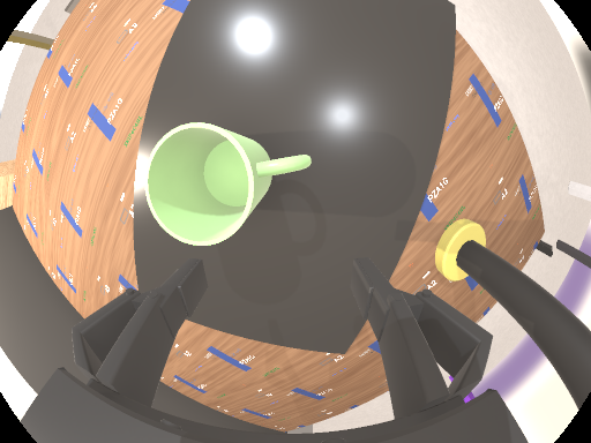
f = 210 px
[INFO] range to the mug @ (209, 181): 8 inches
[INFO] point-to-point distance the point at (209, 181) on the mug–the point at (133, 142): 5 inches
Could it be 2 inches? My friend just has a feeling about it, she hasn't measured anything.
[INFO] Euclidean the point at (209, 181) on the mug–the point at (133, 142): 5 inches
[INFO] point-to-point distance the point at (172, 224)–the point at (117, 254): 9 inches
